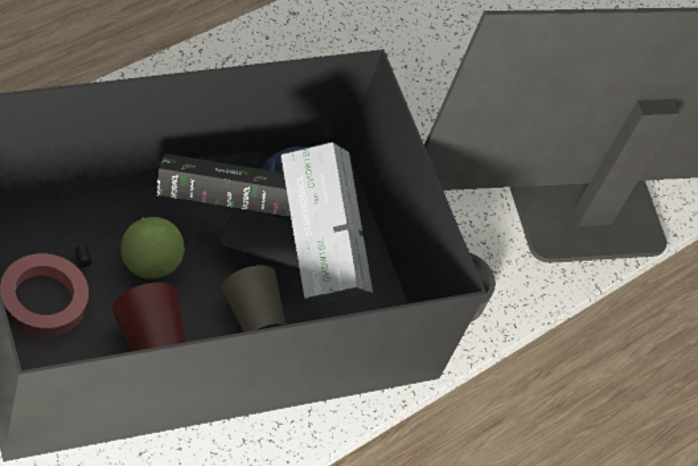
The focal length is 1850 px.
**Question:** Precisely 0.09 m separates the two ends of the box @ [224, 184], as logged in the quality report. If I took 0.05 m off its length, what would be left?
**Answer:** Going by the figure you gave, it's 0.04 m.

